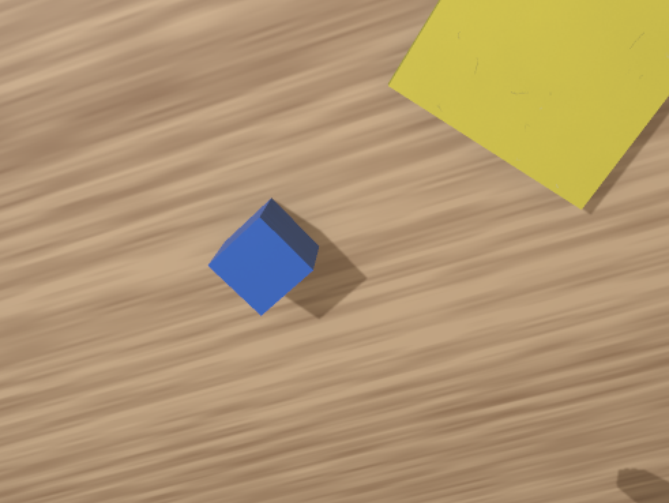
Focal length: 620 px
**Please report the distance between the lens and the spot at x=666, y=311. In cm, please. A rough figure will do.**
24 cm

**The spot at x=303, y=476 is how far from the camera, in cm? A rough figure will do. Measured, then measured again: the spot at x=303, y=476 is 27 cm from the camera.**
27 cm

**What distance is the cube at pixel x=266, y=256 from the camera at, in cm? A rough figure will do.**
21 cm

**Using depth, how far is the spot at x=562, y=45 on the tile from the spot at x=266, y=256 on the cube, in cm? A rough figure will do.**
12 cm

